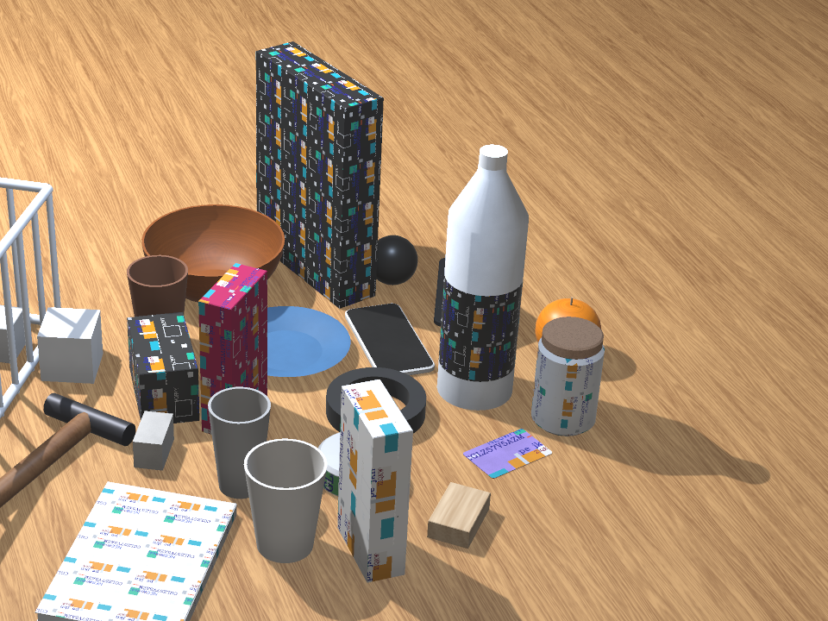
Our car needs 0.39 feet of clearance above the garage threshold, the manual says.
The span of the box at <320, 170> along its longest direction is 1 foot.
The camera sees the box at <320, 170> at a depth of 7 feet.
